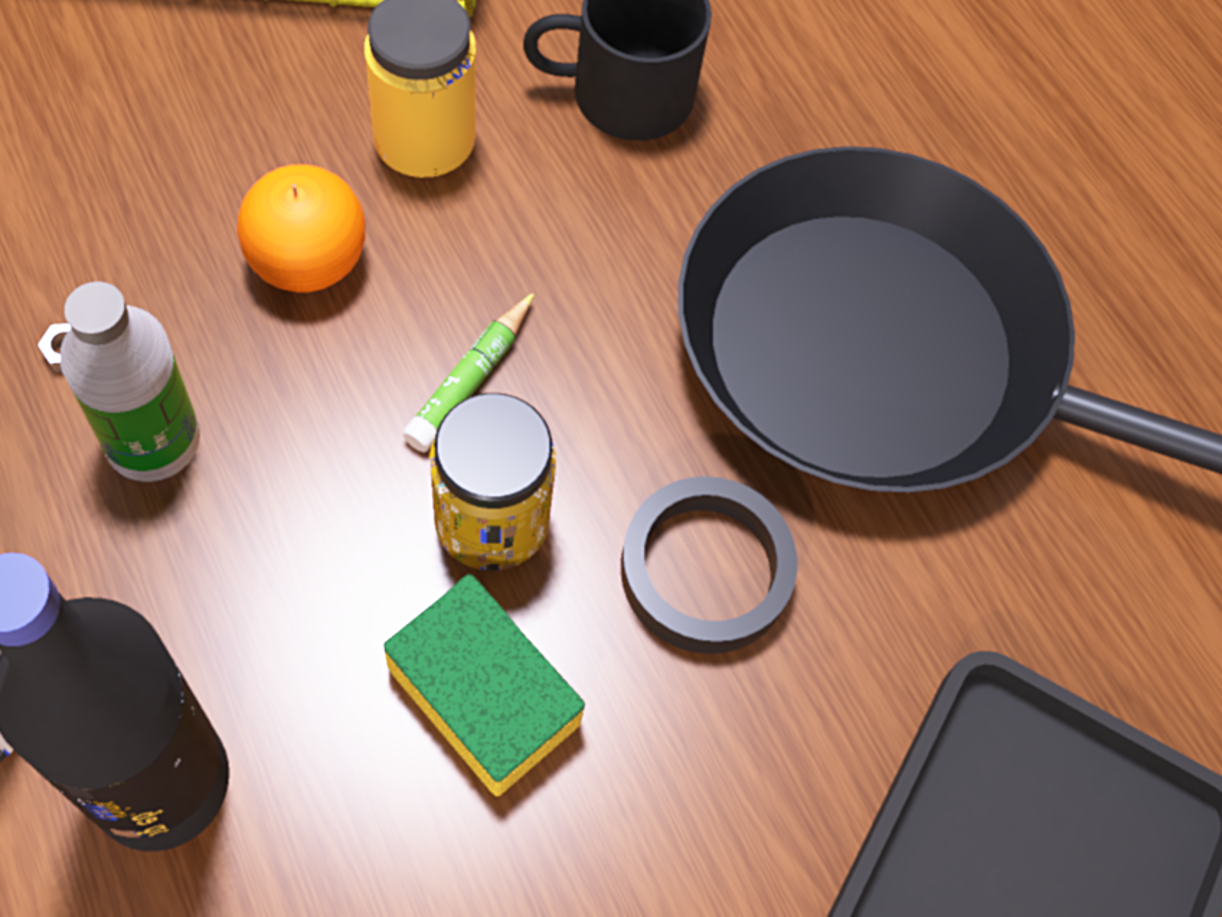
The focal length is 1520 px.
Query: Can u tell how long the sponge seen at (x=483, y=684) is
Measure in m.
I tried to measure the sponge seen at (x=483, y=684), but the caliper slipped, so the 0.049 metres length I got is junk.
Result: 0.101 metres
